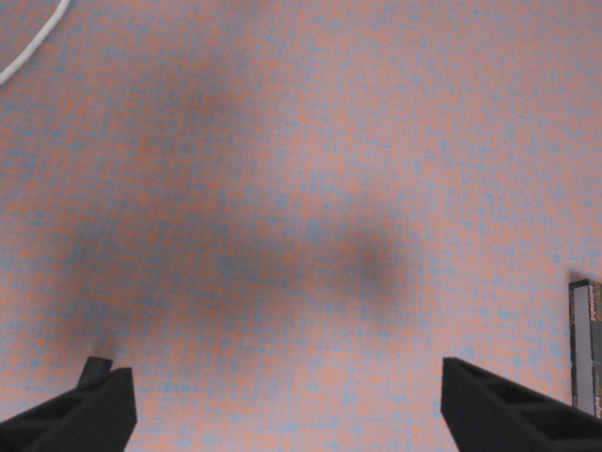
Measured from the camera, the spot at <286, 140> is 7.5 inches away.
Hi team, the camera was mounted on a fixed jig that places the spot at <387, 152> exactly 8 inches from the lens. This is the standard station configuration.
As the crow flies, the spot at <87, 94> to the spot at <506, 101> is 9.4 inches.
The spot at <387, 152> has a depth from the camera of 8 inches.
